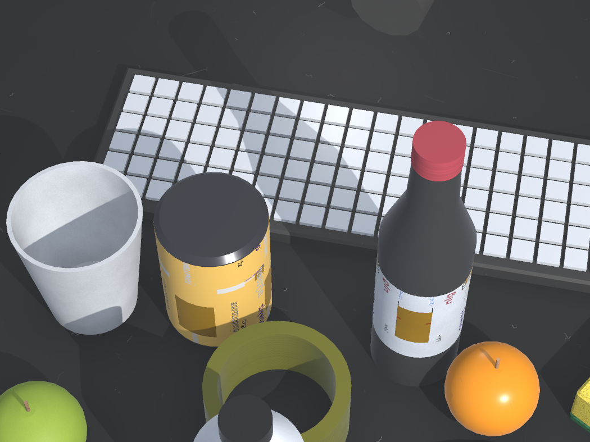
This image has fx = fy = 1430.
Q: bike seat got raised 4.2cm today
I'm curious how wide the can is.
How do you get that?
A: Distance from the camera ≈ 92.4 cm
Edges: (160, 267), (270, 250)
Size in pixels = sqrt((270 - 160)^2 + (267 - 250)^2) = 111 px
Actual size = distance from the camera * size in pixels / focal length = 92.4 * 111 / 1430 = 7.2 cm
